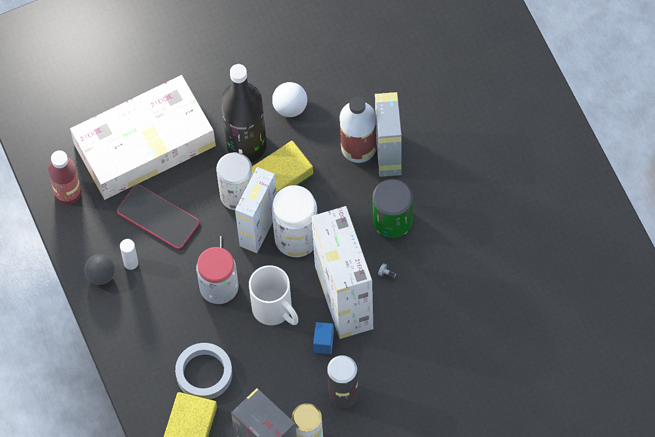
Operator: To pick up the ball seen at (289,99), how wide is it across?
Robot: 0.07 m
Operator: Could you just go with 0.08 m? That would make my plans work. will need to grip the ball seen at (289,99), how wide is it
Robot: 0.07 m
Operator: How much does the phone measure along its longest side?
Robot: 0.15 m
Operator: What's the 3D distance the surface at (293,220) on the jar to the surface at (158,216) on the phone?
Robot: 0.31 m
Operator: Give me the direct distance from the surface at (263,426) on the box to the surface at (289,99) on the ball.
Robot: 0.7 m
